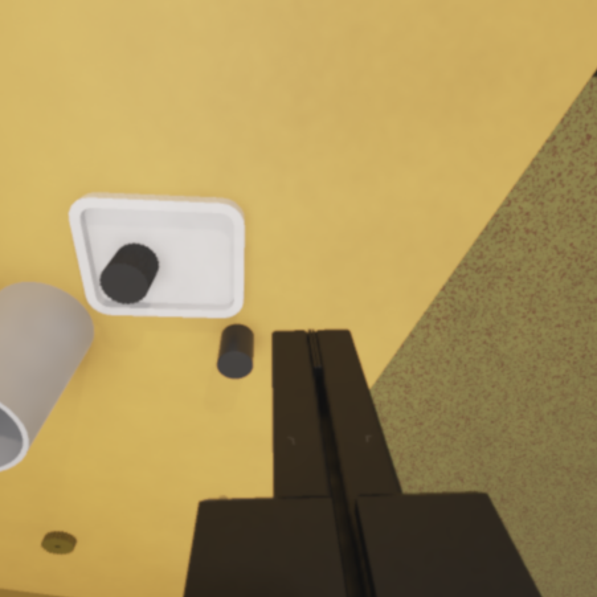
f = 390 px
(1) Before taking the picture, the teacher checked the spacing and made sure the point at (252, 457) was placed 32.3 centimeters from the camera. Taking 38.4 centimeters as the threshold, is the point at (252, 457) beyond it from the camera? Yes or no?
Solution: no
